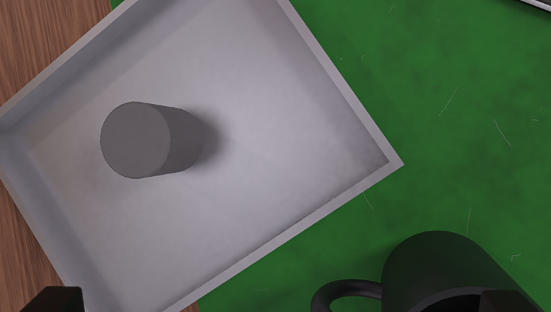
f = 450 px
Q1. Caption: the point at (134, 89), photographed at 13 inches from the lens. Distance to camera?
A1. 13 inches

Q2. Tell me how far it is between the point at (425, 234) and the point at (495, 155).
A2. 2.6 inches

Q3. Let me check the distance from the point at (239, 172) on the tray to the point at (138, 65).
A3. 4.3 inches

